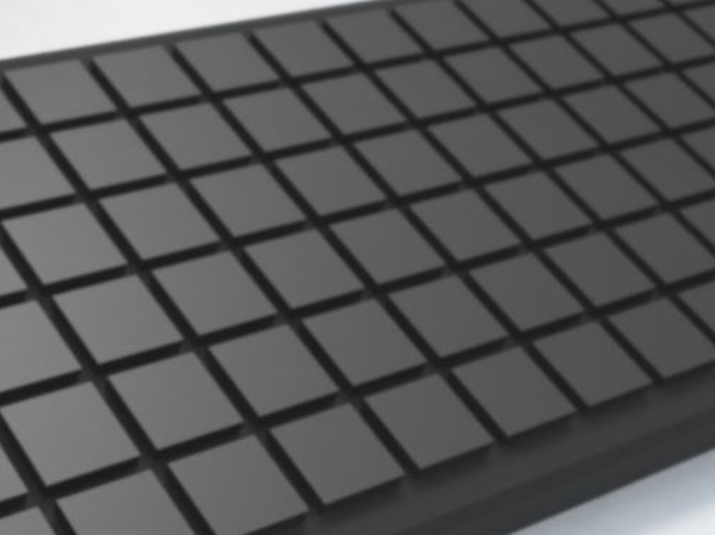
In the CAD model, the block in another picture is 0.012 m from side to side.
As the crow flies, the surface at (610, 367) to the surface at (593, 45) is 0.106 m.
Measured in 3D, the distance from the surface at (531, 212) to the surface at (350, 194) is 0.037 m.
